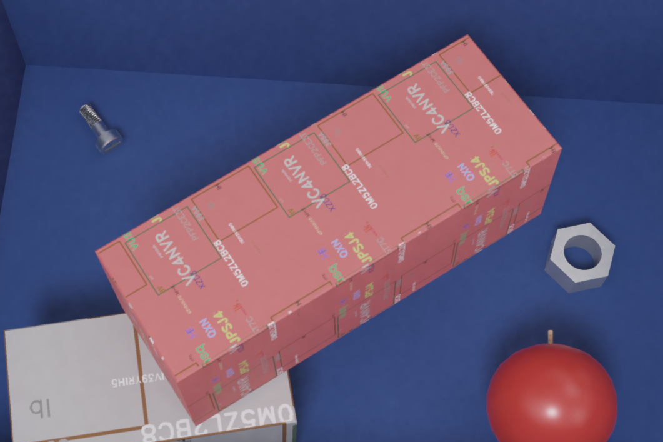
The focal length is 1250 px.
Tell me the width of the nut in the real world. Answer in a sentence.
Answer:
I'd put it at 3.3 centimetres.
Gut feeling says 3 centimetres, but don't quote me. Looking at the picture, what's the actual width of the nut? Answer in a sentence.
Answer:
That'd be about 3.3 centimetres.
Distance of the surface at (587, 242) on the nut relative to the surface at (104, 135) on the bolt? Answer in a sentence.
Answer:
I get 27.8 centimetres.
